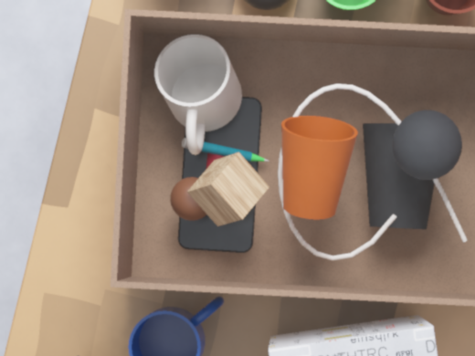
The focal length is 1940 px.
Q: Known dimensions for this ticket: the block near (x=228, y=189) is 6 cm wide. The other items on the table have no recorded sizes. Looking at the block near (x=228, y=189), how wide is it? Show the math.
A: Actual span ≈ 6.0 cm (your figure)
There's nothing to calculate: the width is 6.0 cm.
